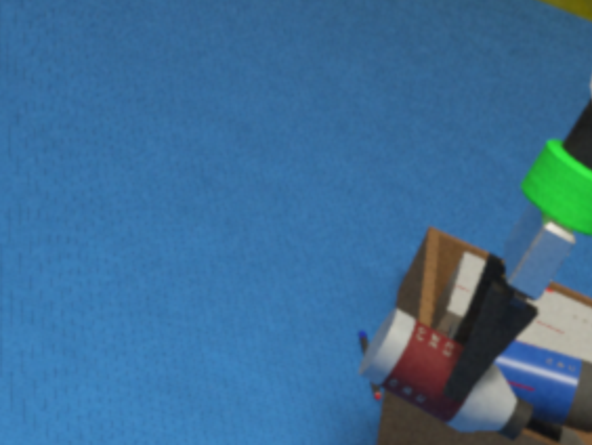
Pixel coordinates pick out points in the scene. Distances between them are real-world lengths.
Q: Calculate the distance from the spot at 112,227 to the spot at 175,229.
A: Approximately 0.3 ft.
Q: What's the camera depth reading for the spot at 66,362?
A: Approximately 6.3 ft.
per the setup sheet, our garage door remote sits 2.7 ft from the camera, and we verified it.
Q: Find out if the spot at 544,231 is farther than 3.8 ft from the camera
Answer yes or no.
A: Yes.
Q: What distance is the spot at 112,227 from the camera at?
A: Approximately 7.2 ft.
